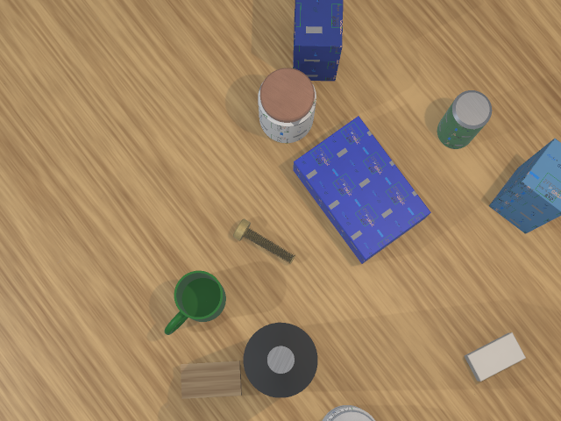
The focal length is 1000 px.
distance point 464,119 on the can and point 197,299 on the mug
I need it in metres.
0.45
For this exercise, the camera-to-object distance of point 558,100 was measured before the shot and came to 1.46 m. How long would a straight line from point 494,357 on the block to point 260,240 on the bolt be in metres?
0.36
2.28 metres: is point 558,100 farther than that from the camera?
Nope
